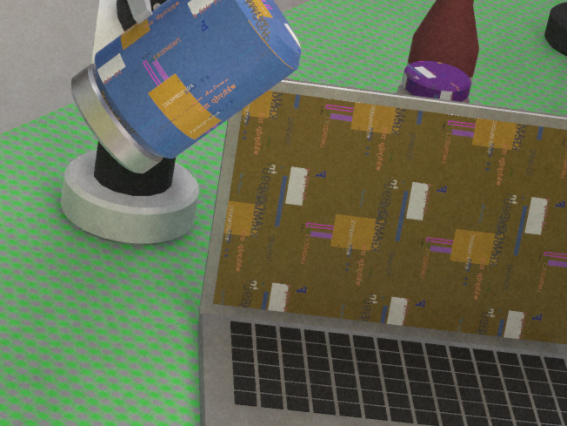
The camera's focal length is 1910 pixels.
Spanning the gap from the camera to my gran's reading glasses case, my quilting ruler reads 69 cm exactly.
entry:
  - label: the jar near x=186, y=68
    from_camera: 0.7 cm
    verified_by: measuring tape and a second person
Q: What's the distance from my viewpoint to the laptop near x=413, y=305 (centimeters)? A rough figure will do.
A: 147 cm
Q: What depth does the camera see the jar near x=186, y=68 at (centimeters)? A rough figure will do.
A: About 97 cm, going by the photo. Is 0.7 cm a typo?
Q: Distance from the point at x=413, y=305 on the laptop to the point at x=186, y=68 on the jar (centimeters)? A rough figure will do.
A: 54 cm
